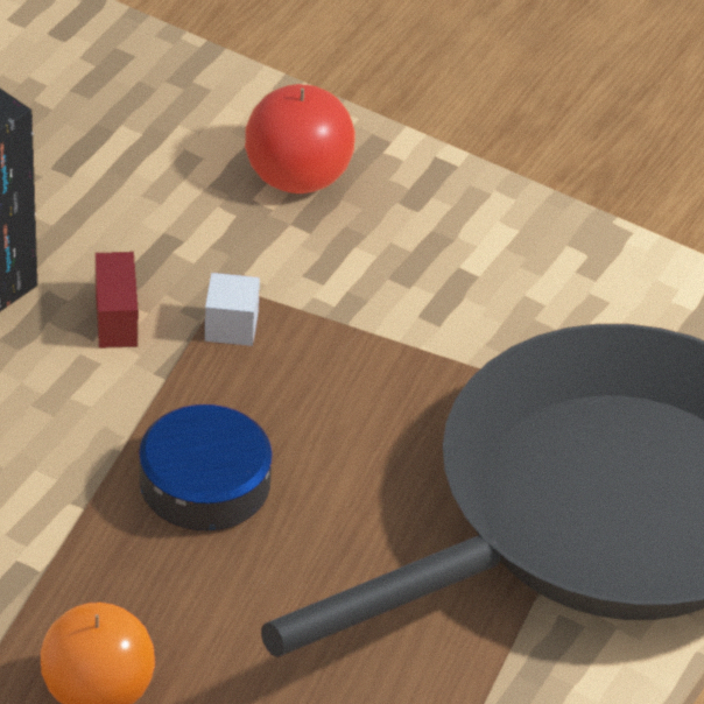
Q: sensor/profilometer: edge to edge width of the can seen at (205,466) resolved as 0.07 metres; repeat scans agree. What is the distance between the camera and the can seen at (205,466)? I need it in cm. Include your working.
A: Actual size ≈ 7.0 cm (given)
Edge pixels: (139, 467), (270, 467)
Apparent size = 270 - 139 = 131 px
Focal length ≈ 3030 px
Distance = focal length × actual size / apparent size = 3030 × 7.0 / 131 = 161.9 cm
